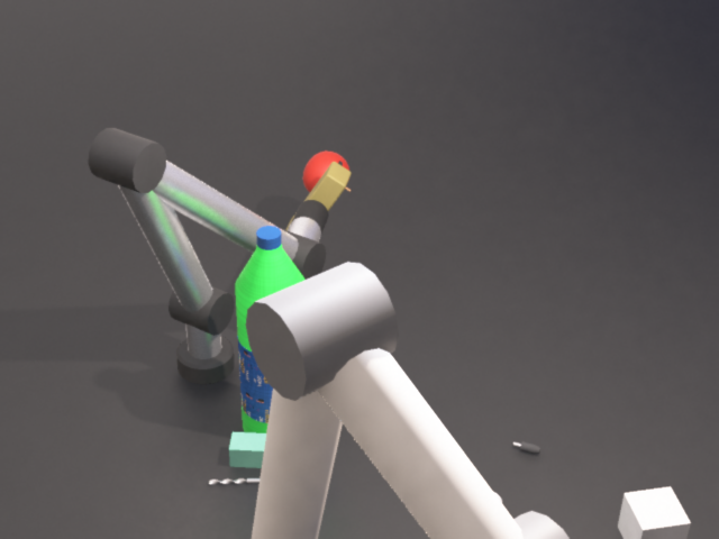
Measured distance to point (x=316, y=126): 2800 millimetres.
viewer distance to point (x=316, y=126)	2800 millimetres
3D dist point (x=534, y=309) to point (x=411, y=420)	1213 millimetres
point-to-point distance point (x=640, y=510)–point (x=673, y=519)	46 millimetres
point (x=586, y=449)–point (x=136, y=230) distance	1018 millimetres
